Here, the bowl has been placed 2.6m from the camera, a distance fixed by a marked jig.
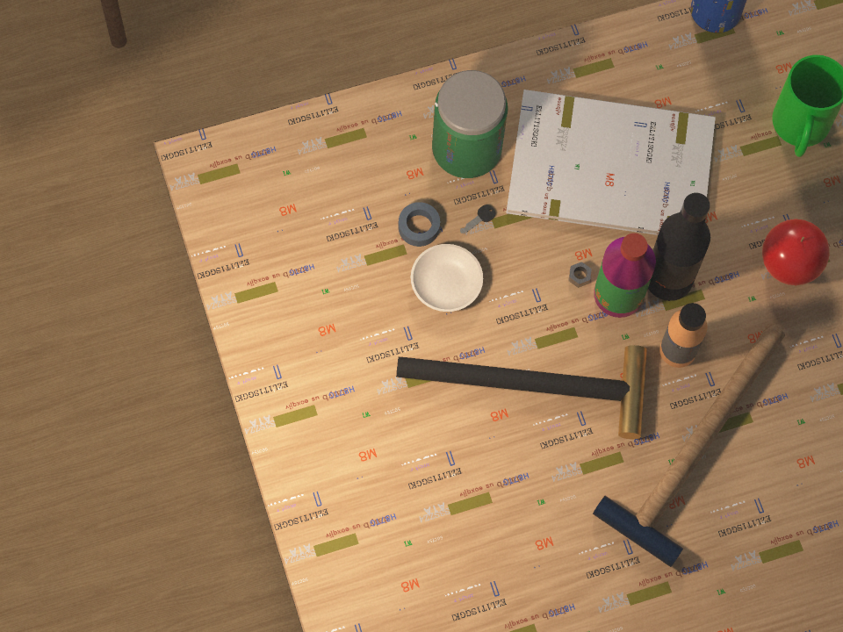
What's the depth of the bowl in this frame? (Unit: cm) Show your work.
Distance = 260.0 cm (given)
There's nothing to calculate: the depth is 260.0 cm.
